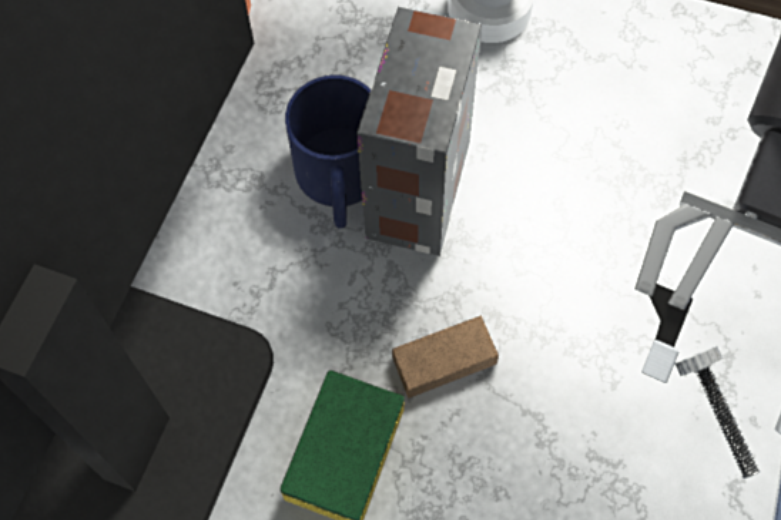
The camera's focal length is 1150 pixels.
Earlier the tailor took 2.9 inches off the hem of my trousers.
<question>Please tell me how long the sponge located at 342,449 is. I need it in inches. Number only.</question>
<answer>3.6</answer>
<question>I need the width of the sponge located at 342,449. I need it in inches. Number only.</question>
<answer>2.4</answer>
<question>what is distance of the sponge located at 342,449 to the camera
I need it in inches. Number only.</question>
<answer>31.5</answer>
